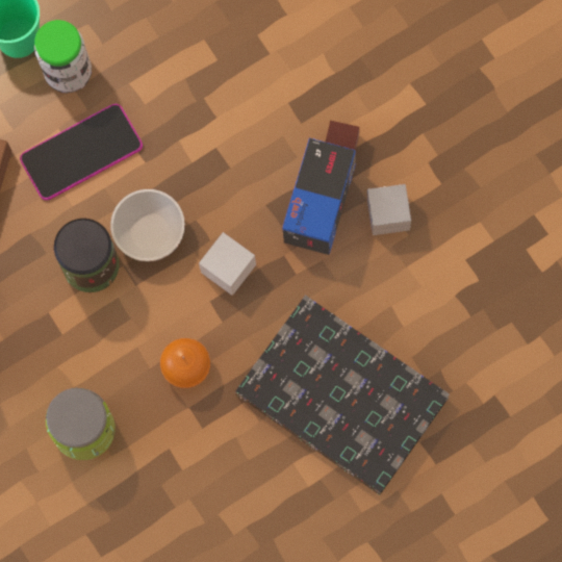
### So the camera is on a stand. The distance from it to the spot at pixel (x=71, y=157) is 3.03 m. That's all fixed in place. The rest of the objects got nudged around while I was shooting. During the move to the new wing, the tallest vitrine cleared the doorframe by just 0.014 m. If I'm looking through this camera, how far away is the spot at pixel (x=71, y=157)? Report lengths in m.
That's given as 3.03 m.

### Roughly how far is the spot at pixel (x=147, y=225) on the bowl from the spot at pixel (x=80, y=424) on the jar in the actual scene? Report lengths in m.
0.29 m

